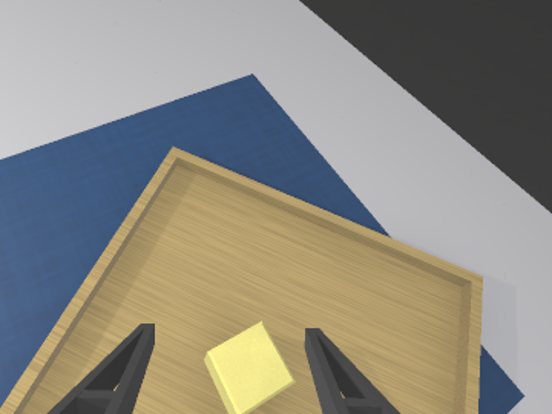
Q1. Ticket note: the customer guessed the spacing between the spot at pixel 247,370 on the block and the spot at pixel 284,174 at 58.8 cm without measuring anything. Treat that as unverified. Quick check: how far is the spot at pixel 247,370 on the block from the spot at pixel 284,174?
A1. ~14 cm

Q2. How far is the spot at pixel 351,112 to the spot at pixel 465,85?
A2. ~128.3 cm

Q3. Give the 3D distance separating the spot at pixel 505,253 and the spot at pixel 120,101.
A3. ~29.7 cm

